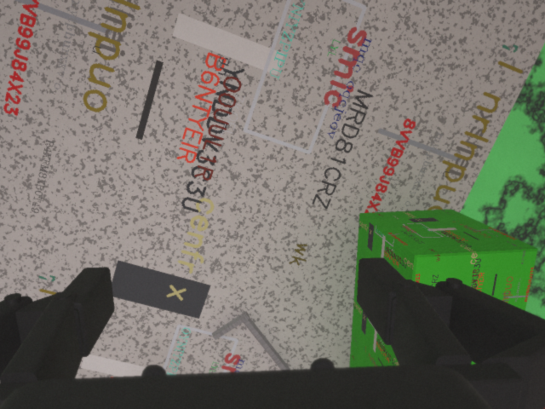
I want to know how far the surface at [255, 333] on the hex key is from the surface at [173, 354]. Going straight from the surface at [255, 333] on the hex key to the surface at [173, 354] covers 0.053 meters.
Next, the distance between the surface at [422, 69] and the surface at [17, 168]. From the surface at [422, 69] to the surface at [17, 168] it is 0.218 meters.
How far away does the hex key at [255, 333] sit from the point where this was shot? The hex key at [255, 333] is at a depth of 0.229 meters.
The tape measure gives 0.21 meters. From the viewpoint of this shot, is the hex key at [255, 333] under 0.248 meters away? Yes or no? Yes.
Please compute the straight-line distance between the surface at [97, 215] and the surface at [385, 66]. Measured point to point, the surface at [97, 215] and the surface at [385, 66] are 0.158 meters apart.
